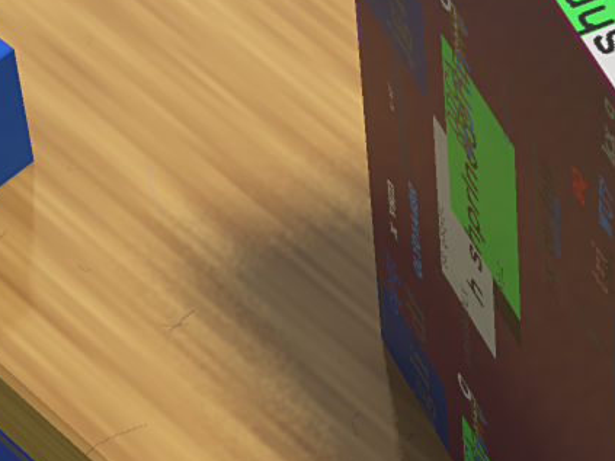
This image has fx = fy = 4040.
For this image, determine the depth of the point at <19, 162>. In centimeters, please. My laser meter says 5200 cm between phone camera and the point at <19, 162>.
5200 cm can't be right. It looks like about 101.7 cm.
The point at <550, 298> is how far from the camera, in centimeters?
Around 82.2 cm.
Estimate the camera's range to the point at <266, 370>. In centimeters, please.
It's 97.6 cm away.
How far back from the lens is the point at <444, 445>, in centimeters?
The camera is 95.7 cm from the point at <444, 445>.
